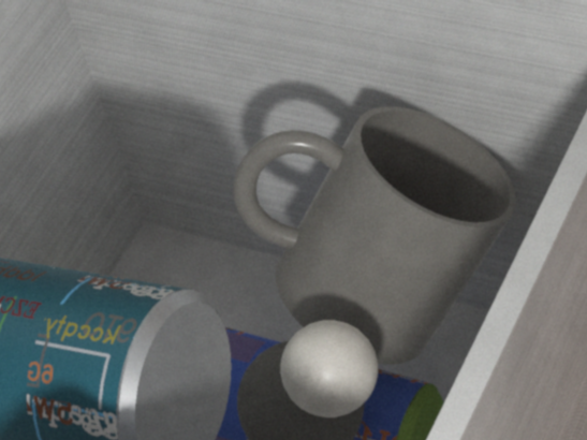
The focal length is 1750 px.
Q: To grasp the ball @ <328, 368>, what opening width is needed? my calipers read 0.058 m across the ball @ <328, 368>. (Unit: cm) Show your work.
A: Actual size = 5.8 cm (from the question)
So the width is 5.8 cm.
